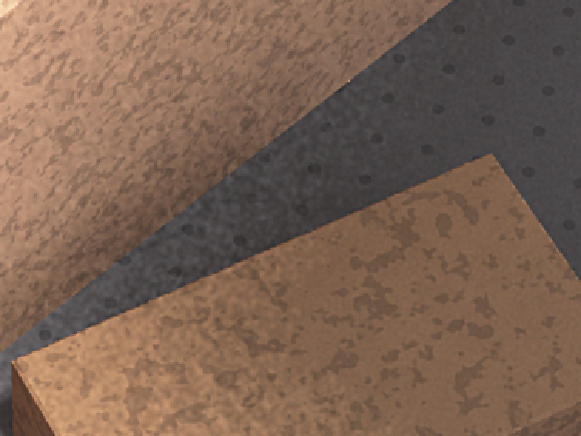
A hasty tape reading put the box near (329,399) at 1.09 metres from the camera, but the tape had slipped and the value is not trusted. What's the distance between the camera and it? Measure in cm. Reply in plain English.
The box near (329,399) sits 80.7 cm from the camera.

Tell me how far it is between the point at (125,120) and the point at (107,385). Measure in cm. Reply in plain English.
Measured in 3D, the distance from the point at (125,120) to the point at (107,385) is 5.9 cm.

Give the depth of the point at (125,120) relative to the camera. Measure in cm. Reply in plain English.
The z-distance from the camera to the point at (125,120) is 82.6 cm.

